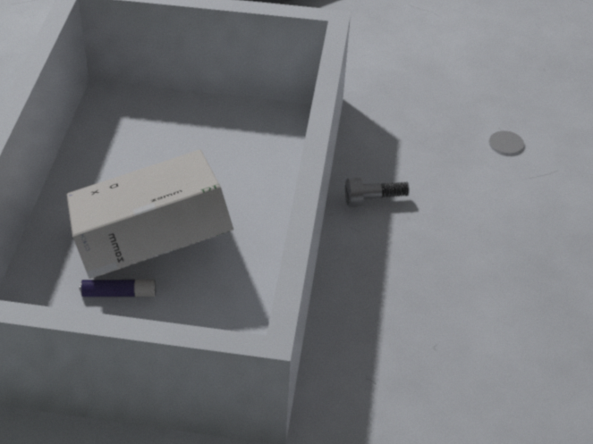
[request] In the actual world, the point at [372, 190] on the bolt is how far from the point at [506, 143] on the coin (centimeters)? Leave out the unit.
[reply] 11.6
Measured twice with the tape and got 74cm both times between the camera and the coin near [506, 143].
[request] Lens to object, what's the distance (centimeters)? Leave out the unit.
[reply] 74
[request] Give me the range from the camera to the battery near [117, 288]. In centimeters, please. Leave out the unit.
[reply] 61.9
